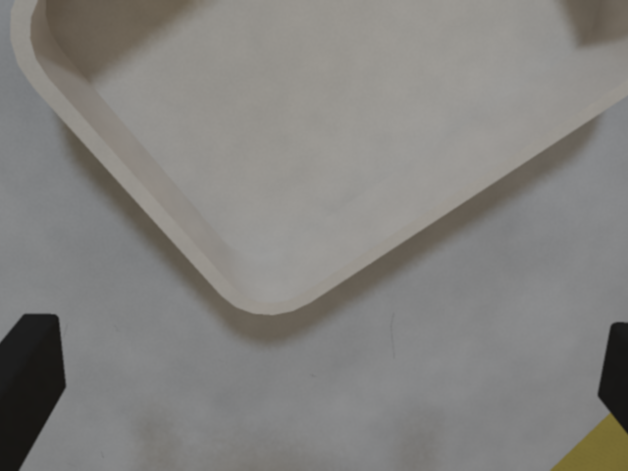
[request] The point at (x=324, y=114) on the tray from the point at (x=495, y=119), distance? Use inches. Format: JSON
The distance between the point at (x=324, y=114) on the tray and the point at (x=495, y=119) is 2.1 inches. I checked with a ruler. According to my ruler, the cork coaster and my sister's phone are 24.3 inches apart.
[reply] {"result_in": 2.1}
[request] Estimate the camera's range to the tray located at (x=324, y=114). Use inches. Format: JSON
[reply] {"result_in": 8.2}
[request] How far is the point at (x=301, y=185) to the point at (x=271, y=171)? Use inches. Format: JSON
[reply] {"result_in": 0.5}
